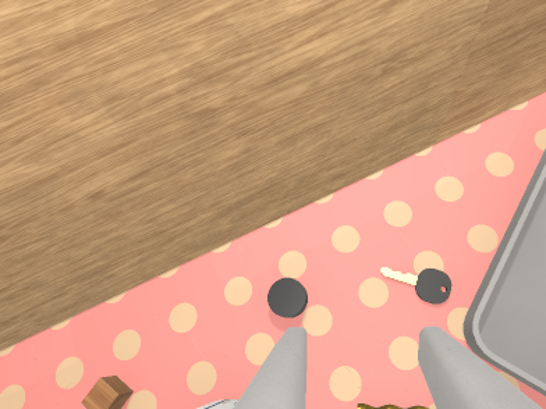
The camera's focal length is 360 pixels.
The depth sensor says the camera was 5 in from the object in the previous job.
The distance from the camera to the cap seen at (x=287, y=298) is 9 in.
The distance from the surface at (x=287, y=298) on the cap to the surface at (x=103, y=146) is 21 in.
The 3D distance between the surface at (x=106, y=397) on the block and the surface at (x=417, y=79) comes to 33 in.
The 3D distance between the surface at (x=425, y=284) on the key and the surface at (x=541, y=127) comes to 6 in.
